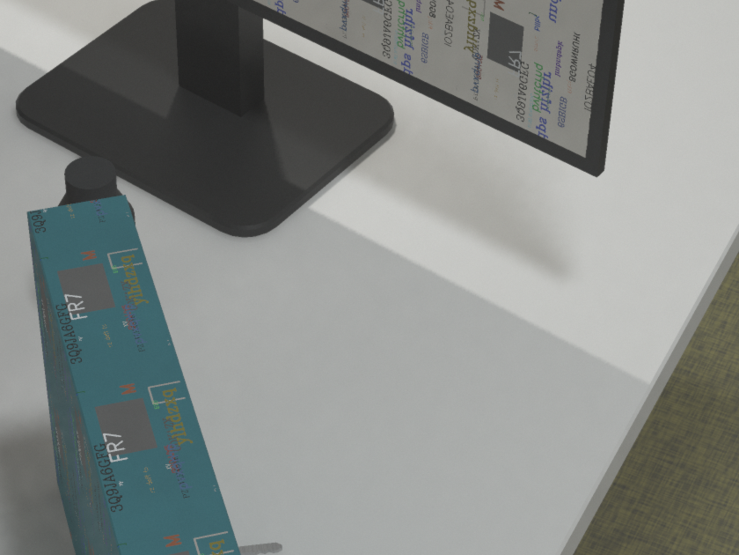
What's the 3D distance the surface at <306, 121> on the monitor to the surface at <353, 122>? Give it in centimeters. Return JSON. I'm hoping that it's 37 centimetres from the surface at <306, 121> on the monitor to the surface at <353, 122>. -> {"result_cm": 3}
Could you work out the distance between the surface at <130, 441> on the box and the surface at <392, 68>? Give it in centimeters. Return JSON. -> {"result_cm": 42}
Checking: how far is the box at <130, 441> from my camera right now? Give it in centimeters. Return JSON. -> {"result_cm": 104}
